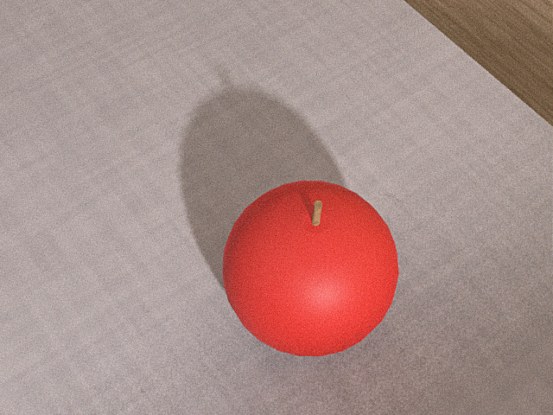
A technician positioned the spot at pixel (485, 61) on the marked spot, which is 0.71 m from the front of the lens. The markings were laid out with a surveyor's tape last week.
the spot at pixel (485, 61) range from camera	0.71 m.
